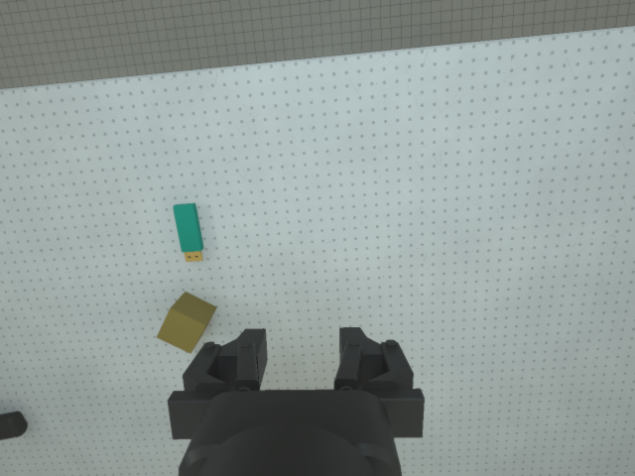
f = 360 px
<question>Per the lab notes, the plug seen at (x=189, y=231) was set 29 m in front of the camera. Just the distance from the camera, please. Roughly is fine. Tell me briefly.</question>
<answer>That 29 m doesn't fit this picture. I'd estimate 29 centimeters.</answer>
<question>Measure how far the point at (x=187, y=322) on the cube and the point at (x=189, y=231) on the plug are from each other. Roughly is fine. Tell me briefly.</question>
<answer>Somewhere around 7 centimeters.</answer>
